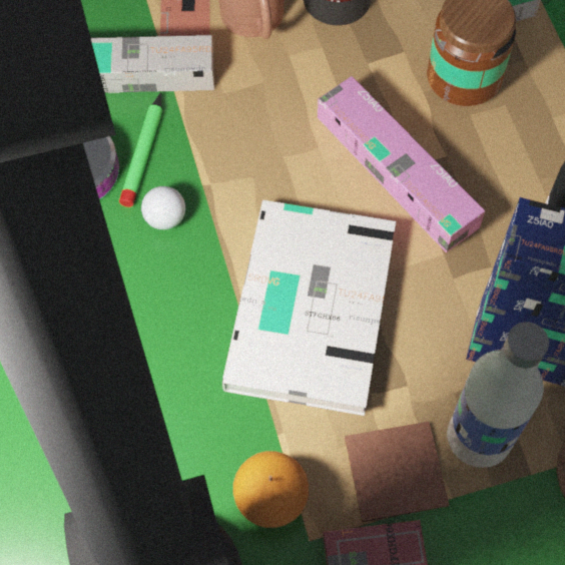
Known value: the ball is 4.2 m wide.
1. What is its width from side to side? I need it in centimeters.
It looks closer to 4.2 cm, so I'd double-check that 4.2 m.
